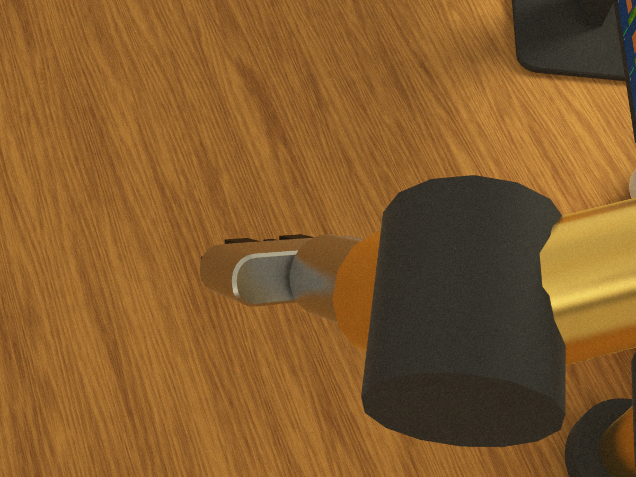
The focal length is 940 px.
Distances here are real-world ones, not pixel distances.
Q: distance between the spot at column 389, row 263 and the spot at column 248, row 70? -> Estimated: 76.7 centimetres.
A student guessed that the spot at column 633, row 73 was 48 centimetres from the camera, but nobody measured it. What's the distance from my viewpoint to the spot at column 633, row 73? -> Its depth is about 101.4 centimetres.
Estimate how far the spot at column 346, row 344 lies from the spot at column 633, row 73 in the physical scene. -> Straight line: 42.7 centimetres.
